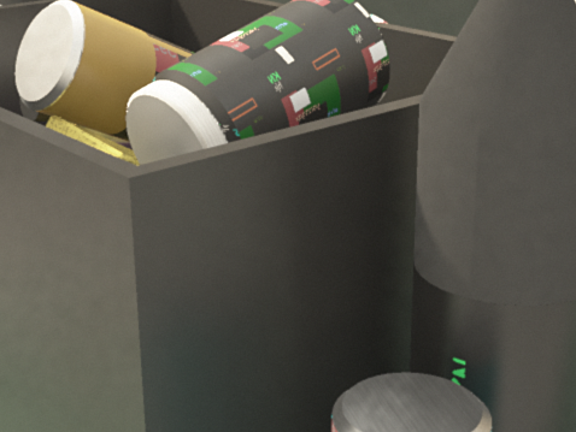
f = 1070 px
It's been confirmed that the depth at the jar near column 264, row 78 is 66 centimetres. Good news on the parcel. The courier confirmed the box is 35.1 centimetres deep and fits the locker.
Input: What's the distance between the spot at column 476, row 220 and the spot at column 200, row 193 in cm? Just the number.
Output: 13.9
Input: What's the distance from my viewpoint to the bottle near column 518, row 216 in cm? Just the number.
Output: 52.9
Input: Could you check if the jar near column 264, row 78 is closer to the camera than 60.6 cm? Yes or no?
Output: no
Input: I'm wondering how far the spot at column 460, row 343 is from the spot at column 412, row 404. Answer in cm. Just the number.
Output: 5.2
